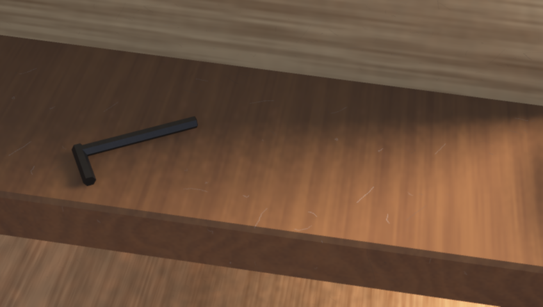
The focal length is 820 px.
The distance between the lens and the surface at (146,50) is 42 centimeters.
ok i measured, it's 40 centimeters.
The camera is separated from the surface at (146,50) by 40 centimeters.
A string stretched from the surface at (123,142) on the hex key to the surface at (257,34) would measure 8 centimeters.
